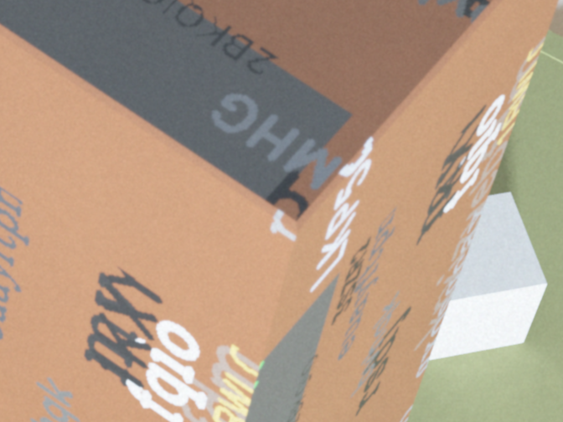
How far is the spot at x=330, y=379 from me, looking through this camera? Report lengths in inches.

18.7 in

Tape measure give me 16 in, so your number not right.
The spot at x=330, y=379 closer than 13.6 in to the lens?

No

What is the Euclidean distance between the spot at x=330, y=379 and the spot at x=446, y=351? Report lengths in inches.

5.3 in

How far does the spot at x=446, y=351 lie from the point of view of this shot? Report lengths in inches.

21.2 in

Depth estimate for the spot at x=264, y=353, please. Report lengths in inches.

14.3 in

